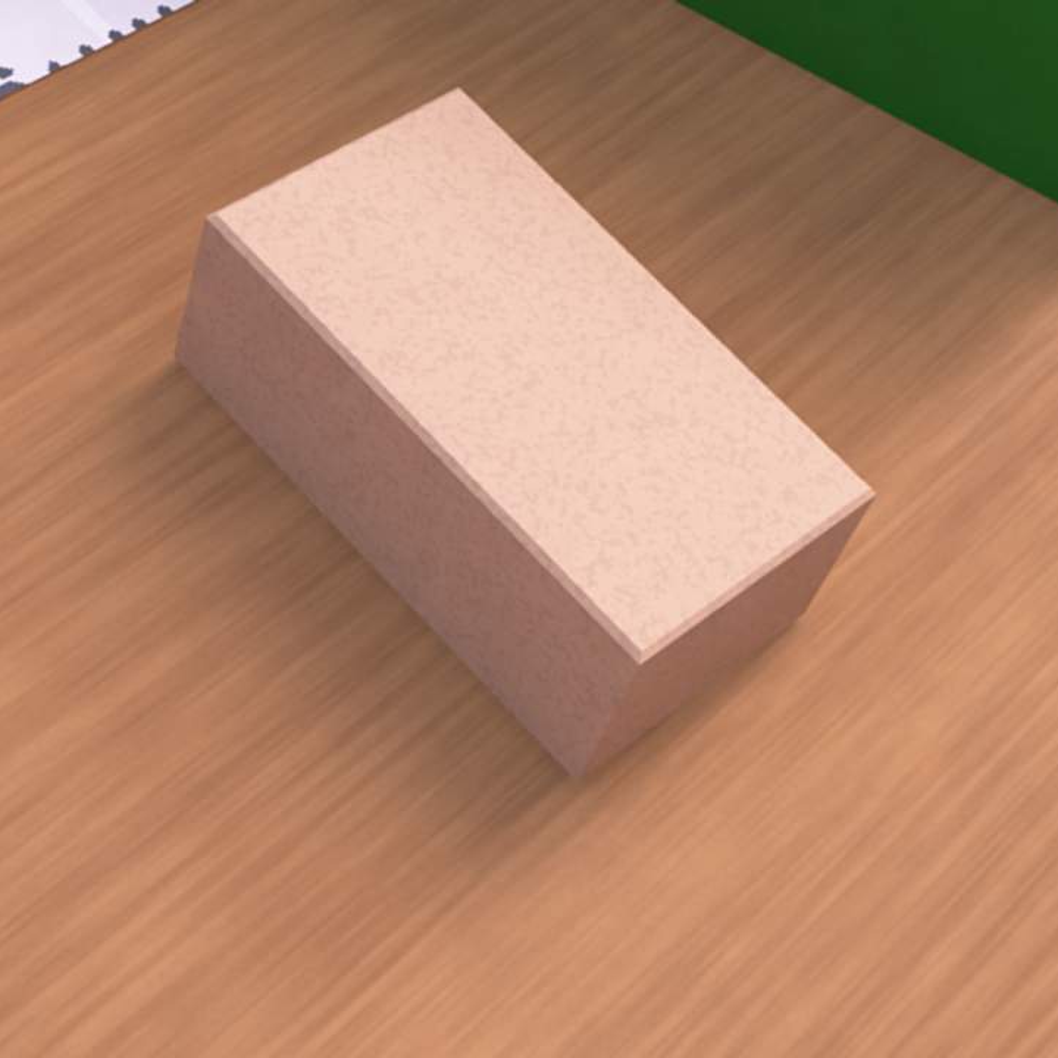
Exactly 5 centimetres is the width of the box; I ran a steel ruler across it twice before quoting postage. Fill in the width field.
5 centimetres
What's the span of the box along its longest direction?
around 8 centimetres
